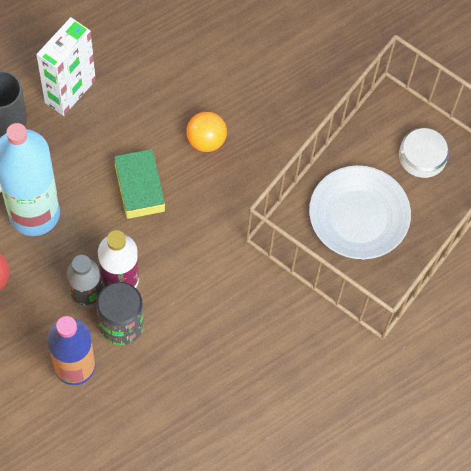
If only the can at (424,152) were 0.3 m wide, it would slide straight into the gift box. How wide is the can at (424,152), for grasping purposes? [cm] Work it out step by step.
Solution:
Depth: about 259.0 cm
Edge pixels: (401, 145), (446, 160)
Apparent size = sqrt((446 - 401)^2 + (160 - 145)^2) = 47 px
Focal length: about 1490 px
Real size = depth * apparent size / focal length = 259.0 * 47 / 1490 = 8.2 cm
